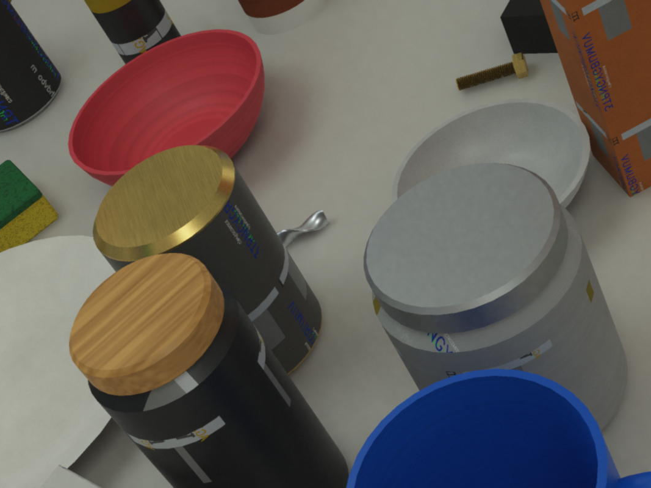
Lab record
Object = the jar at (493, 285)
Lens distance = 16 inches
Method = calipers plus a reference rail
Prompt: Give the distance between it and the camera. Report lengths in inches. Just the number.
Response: 16

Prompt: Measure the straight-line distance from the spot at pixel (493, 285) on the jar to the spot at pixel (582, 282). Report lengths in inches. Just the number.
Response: 1.6

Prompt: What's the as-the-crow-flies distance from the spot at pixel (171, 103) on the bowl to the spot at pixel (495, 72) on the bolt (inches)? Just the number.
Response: 8.9

